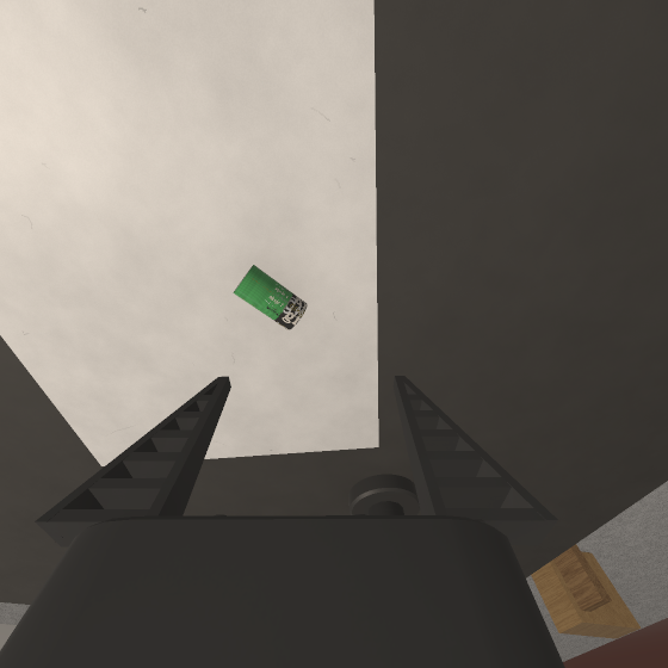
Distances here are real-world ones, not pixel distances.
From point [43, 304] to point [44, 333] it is 3 cm.
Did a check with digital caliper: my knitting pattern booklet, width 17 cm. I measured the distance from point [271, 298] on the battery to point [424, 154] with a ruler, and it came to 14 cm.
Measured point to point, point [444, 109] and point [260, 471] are 39 cm apart.
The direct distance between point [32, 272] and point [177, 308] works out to 11 cm.
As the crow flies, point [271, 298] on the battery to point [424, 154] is 14 cm.
